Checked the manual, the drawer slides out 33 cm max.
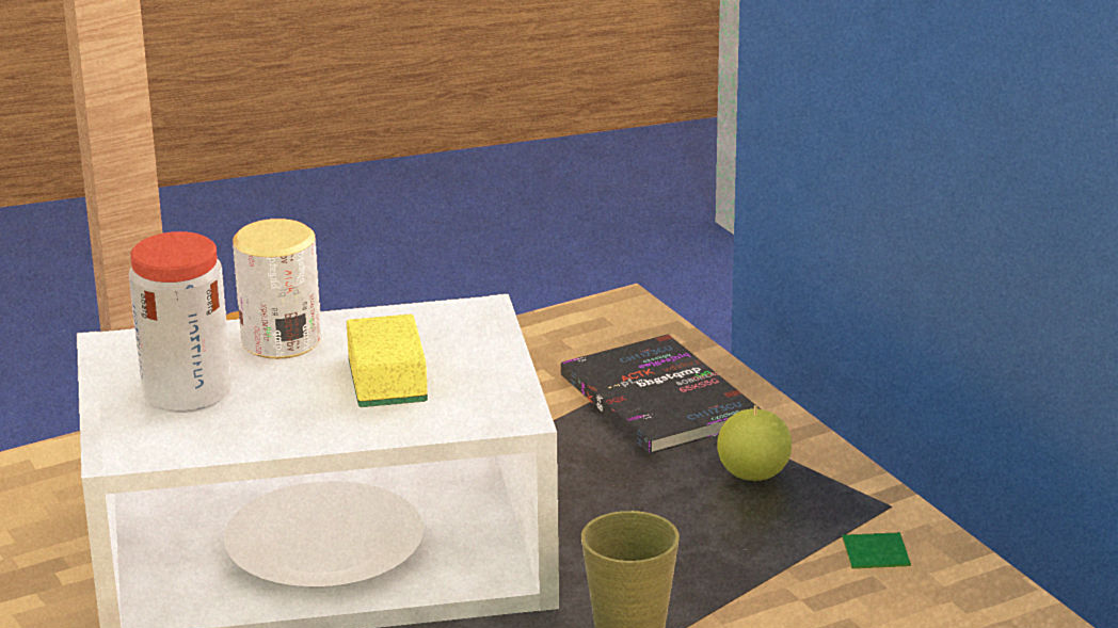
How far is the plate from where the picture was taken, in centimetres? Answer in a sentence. The plate is at a depth of 243 cm.
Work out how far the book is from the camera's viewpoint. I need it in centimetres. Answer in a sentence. The z-distance from the camera to the book is 267 cm.
